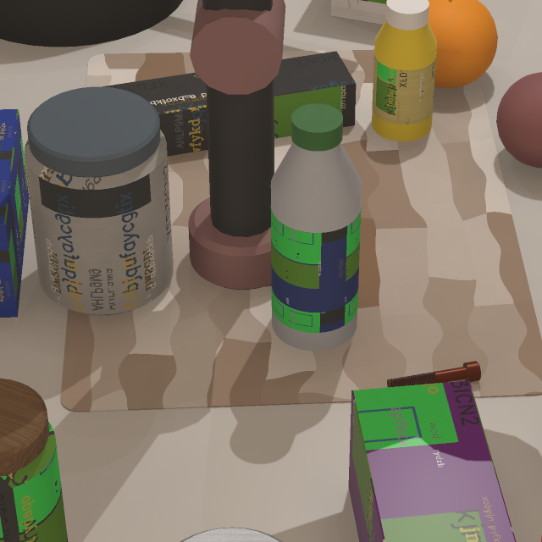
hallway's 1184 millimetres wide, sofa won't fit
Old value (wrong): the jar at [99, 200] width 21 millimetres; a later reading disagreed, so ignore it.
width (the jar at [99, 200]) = 83 millimetres
